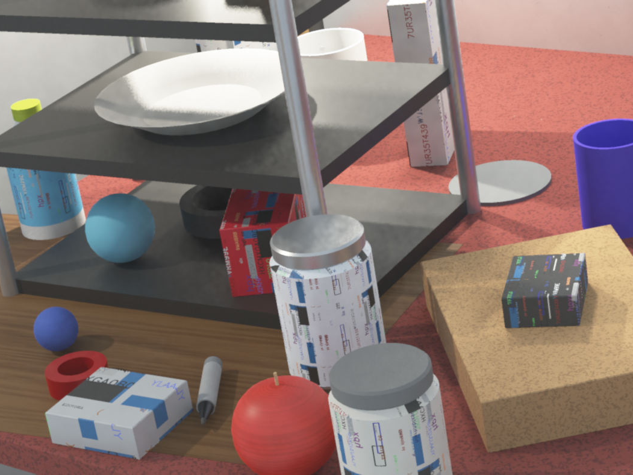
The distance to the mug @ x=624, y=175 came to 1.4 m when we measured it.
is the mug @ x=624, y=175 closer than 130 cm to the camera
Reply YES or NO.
NO
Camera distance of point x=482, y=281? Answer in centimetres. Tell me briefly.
131 cm.
